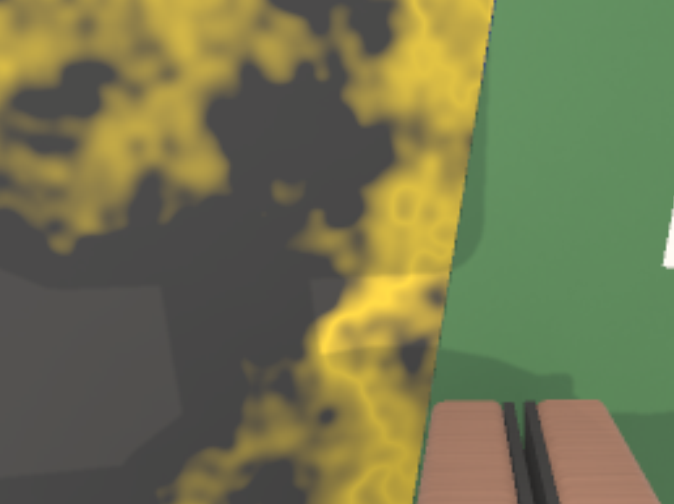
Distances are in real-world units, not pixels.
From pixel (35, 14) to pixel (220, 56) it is 17 mm.
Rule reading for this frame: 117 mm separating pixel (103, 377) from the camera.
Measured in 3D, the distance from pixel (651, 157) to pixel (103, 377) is 68 mm.
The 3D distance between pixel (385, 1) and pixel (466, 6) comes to 9 mm.
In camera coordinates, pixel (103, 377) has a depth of 117 mm.
